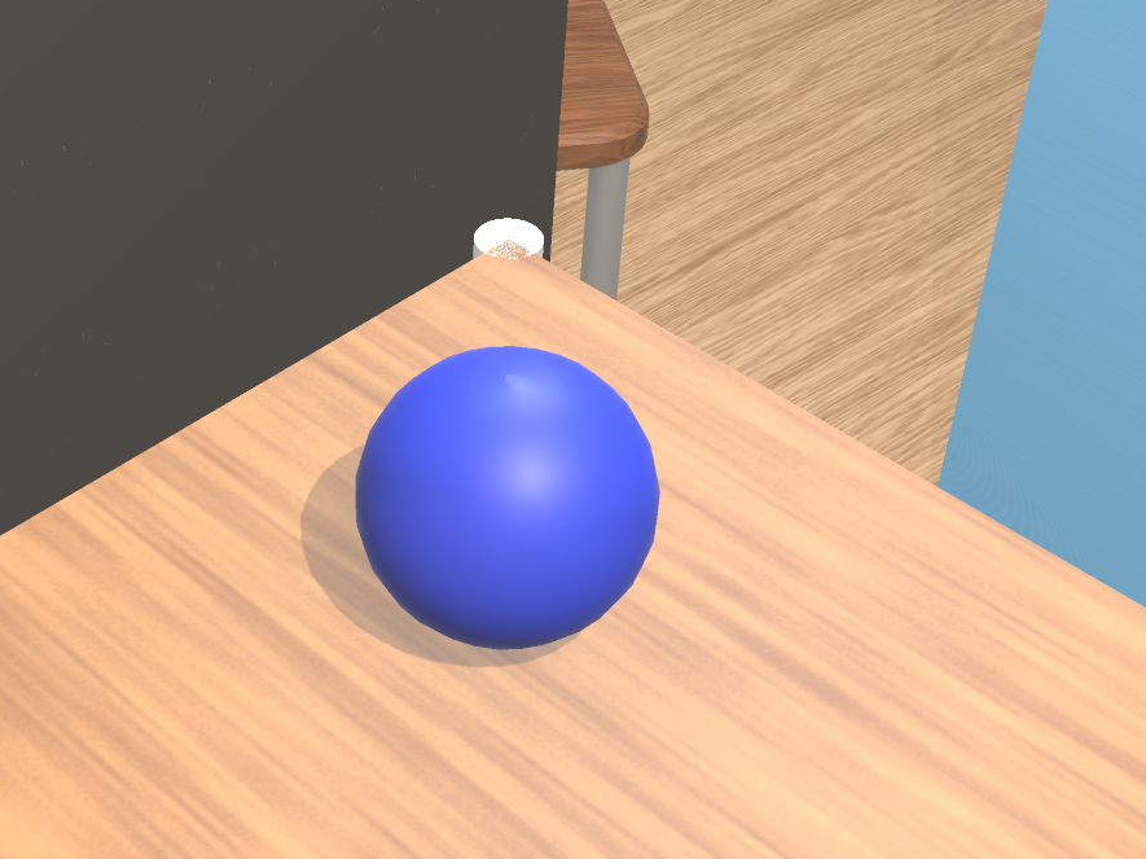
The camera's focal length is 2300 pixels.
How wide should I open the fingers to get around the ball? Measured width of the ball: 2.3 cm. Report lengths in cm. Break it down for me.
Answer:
Physical size ≈ 2.3 cm (your figure)
So the width is 2.3 cm.
